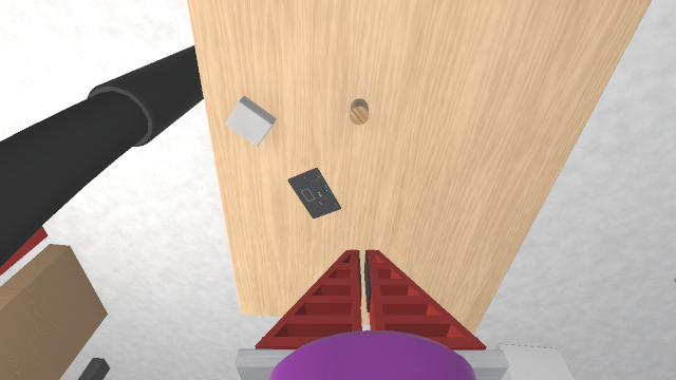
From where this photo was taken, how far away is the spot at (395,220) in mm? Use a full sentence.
The spot at (395,220) has a depth from the camera of 529mm.
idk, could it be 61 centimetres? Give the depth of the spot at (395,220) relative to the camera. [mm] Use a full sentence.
The distance from the camera to the spot at (395,220) is 529mm.
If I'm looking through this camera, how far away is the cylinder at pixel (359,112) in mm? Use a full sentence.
Relative to the camera, the cylinder at pixel (359,112) sits at a depth of 398mm.
